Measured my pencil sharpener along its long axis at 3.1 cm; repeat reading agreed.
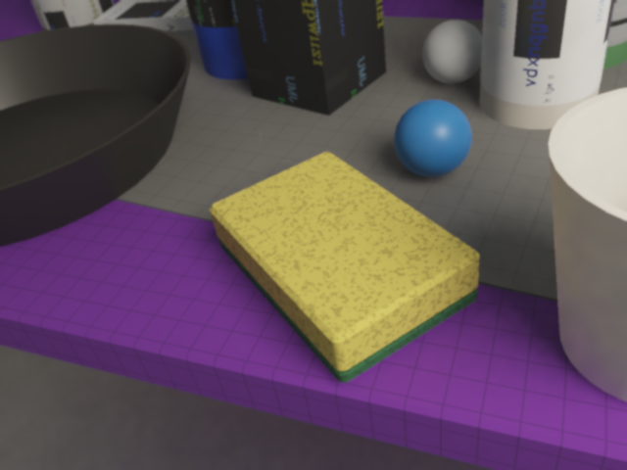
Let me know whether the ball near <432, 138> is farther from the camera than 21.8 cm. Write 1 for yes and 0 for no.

1

